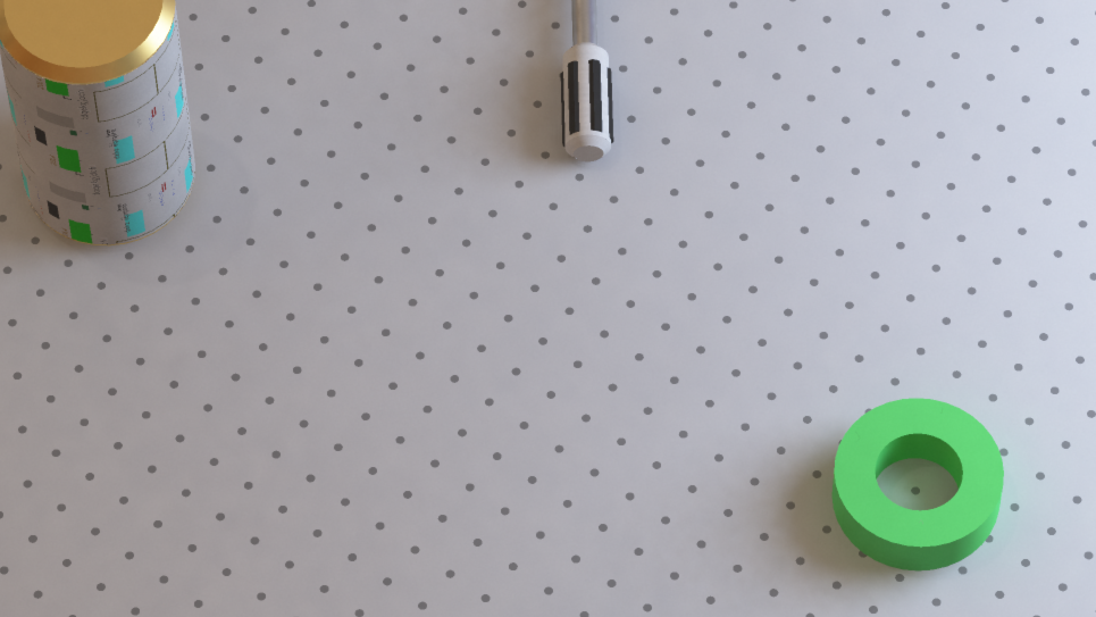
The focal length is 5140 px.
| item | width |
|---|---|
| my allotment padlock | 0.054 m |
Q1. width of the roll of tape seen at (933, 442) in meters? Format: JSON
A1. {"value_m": 0.06}

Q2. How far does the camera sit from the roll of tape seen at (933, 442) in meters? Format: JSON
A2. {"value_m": 1.89}

